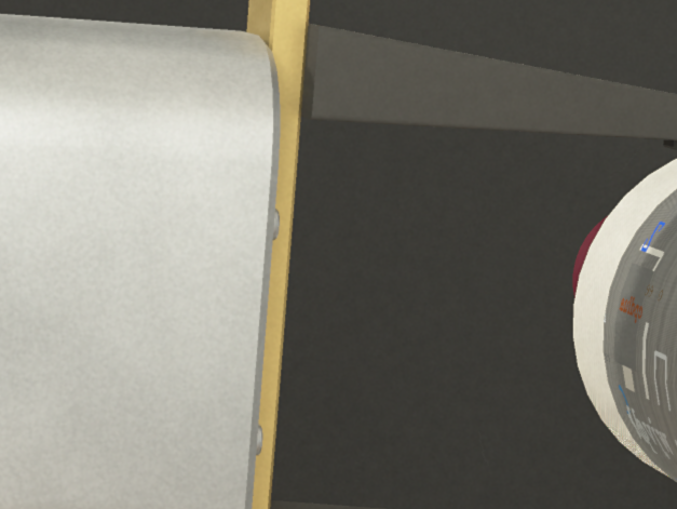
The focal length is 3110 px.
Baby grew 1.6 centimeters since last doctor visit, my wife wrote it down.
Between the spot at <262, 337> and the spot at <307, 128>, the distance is 32 centimeters.
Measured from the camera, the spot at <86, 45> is 48 centimeters away.
